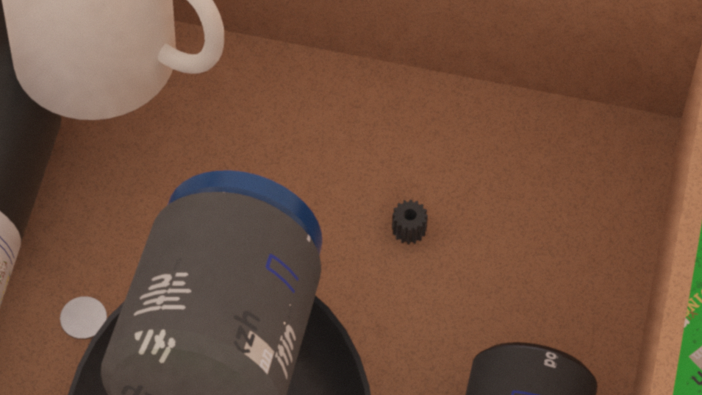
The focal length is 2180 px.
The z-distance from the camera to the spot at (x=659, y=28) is 1.18 meters.
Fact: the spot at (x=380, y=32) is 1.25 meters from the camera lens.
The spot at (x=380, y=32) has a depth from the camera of 1.25 meters.
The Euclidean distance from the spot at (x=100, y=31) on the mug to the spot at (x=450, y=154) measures 0.24 meters.
